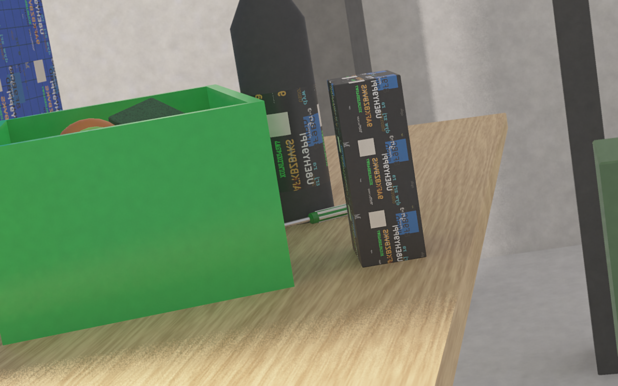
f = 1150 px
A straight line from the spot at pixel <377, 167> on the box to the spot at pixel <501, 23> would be 360.4 centimetres long.
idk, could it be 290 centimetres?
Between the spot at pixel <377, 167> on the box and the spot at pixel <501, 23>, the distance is 360.4 centimetres.
